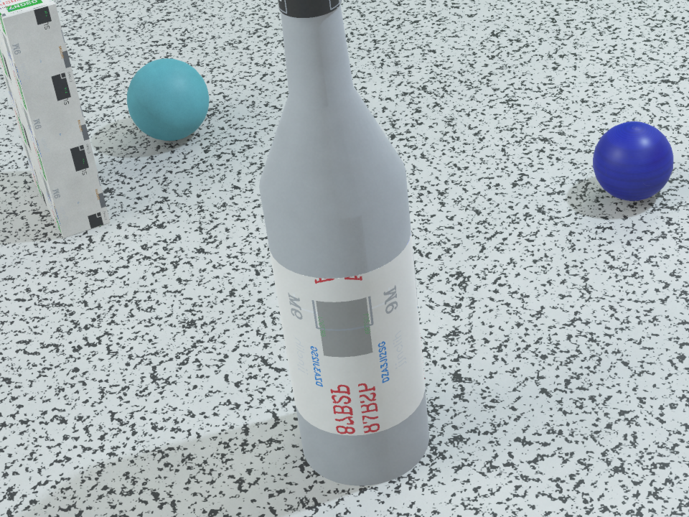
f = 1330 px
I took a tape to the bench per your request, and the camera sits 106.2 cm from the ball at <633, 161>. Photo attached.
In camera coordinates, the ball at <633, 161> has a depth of 106.2 cm.
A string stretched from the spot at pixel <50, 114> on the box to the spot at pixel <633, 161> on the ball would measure 47.1 cm.
